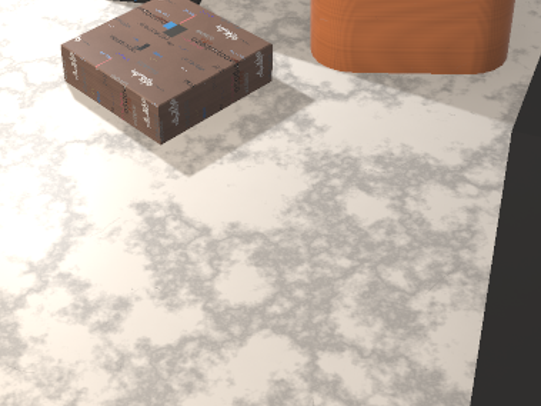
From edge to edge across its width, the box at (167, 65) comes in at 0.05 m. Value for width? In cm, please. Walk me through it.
Real size = 5.0 cm (given)
So the width is 5.0 cm.
